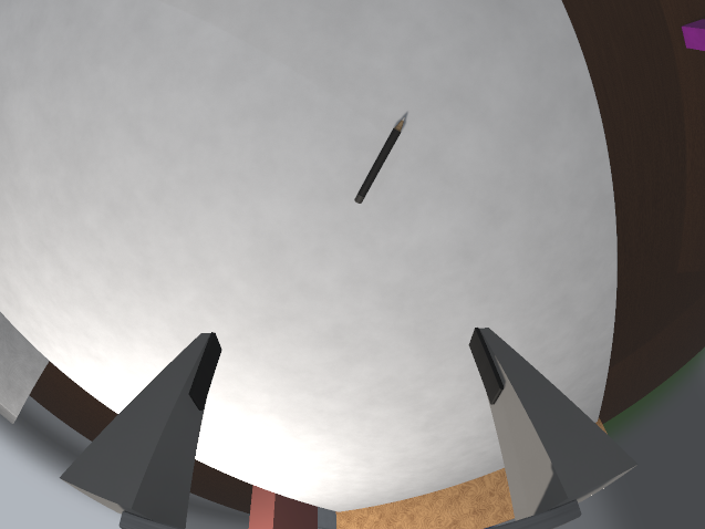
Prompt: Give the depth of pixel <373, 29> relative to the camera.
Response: 220 mm

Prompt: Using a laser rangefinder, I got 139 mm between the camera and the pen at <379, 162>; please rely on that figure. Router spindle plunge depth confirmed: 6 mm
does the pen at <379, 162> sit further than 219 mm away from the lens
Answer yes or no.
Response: no

